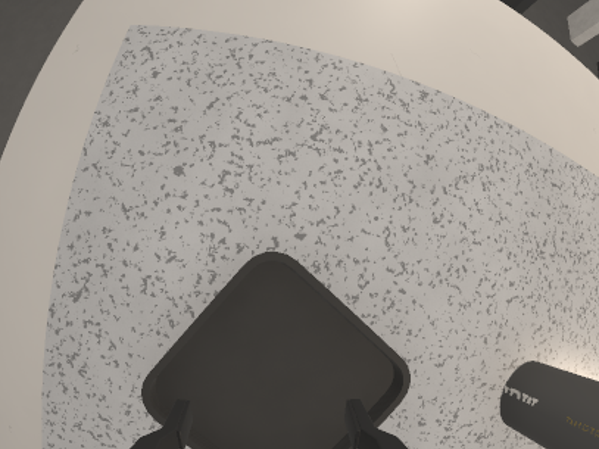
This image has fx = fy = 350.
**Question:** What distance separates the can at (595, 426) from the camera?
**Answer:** 118 mm

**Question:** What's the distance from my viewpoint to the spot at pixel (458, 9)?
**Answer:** 243 mm

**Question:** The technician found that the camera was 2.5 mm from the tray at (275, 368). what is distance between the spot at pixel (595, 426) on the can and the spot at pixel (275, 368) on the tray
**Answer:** 187 mm

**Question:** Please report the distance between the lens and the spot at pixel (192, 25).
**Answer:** 207 mm

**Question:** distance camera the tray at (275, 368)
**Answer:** It looks closer to 184 mm, so I'd double-check that 2.5 mm.

